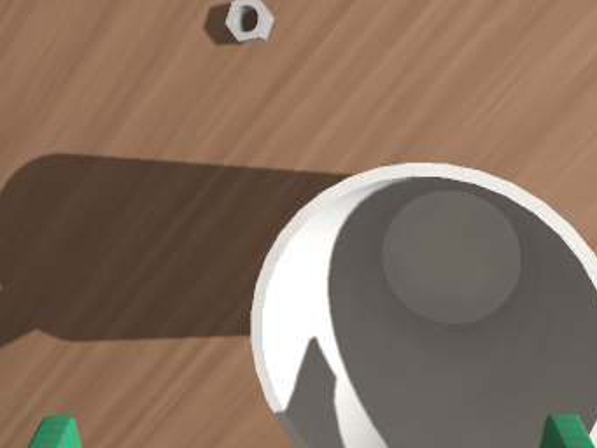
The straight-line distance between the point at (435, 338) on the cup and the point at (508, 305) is 3 centimeters.
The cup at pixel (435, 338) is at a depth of 22 centimeters.
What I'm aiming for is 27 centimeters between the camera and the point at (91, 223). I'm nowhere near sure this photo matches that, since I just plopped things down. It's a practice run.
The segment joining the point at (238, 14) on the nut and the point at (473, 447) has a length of 18 centimeters.
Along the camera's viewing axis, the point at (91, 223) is 28 centimeters out.
